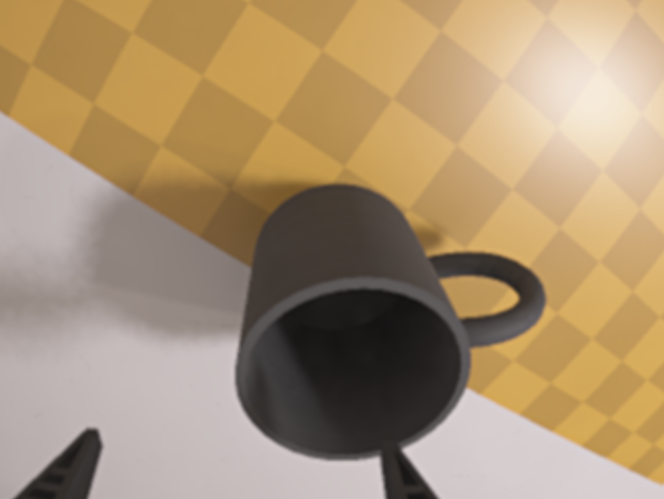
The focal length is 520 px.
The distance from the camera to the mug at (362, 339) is 21.6 cm.
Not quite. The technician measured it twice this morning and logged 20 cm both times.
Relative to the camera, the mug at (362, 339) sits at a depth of 20 cm.
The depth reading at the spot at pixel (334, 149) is 18.1 cm.
